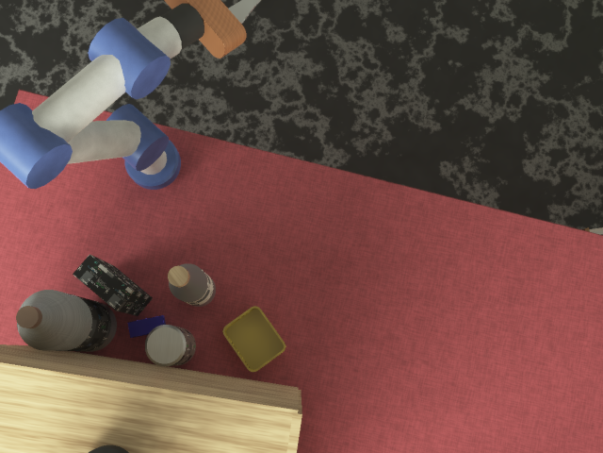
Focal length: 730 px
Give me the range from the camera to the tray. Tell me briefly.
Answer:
Measured from the camera, the tray is 50.4 in away.
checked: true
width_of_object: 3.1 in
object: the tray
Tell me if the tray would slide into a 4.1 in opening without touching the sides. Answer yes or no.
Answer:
Yes
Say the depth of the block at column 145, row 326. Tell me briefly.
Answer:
In camera coordinates, the block at column 145, row 326 has a depth of 49.9 in.
